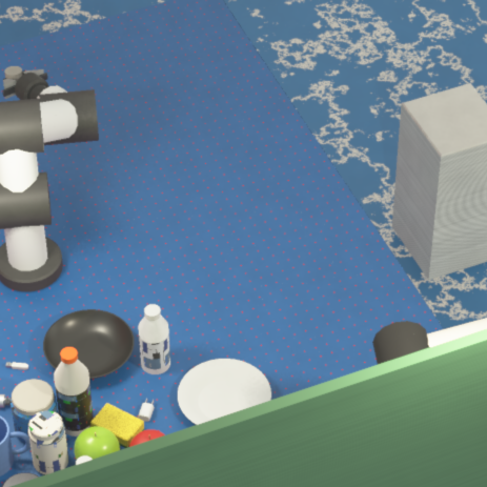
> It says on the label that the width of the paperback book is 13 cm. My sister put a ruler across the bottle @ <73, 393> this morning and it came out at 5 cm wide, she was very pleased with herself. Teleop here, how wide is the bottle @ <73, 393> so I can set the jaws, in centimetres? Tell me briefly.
5 cm
